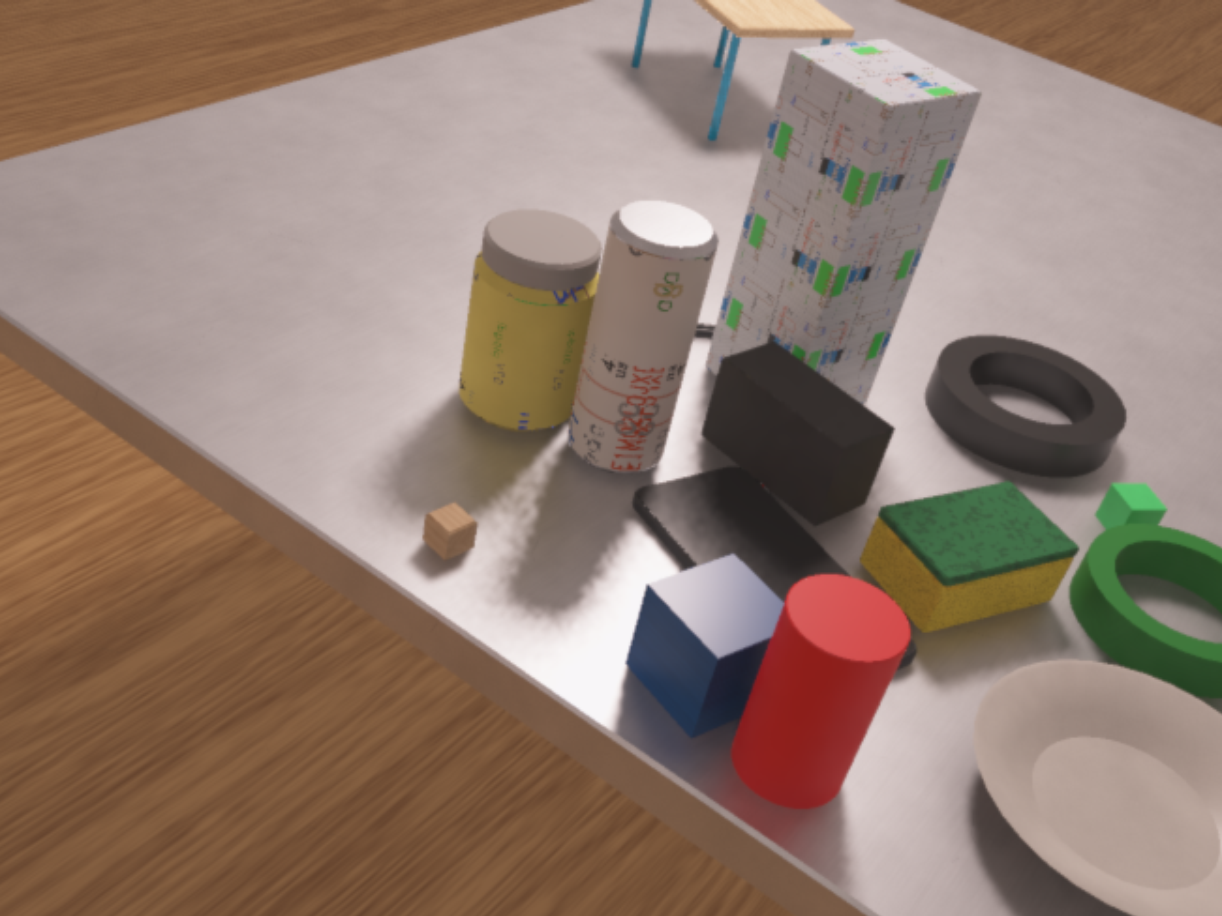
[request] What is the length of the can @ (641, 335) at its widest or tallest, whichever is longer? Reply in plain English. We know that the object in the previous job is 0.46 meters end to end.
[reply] 0.14 meters.
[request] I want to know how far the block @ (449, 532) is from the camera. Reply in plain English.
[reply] Its depth is about 0.609 meters.
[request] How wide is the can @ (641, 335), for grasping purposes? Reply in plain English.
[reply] About 0.051 meters across.
